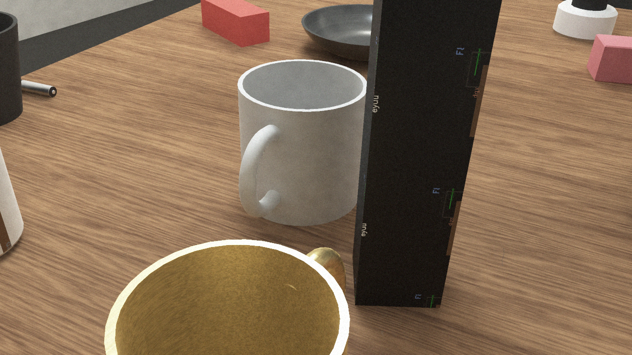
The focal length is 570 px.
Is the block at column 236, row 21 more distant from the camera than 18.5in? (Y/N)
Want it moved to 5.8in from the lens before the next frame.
Y

